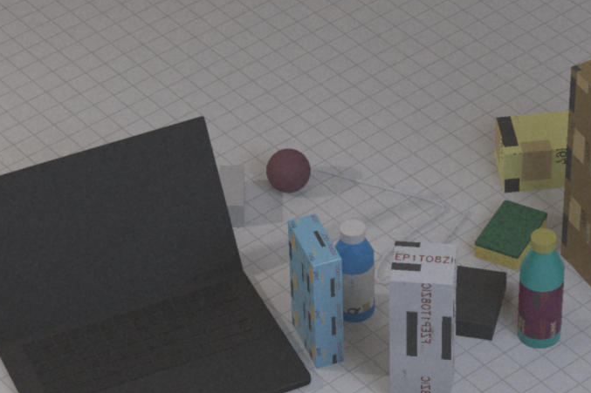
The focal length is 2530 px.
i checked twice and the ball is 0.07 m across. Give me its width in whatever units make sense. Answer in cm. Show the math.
Actual span ≈ 7.0 cm (as stated)
Answer: 7.0 cm
